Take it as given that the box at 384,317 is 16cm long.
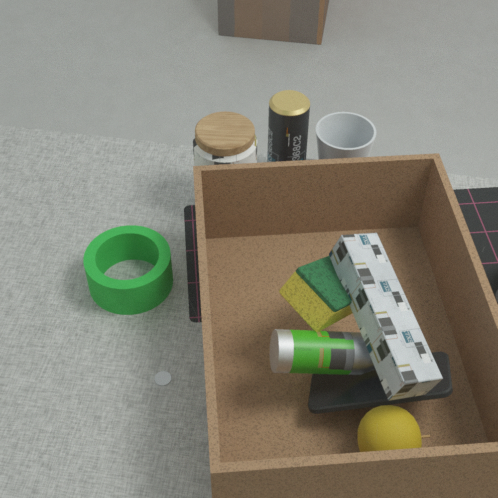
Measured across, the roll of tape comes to 9cm.
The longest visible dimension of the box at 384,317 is 16cm.
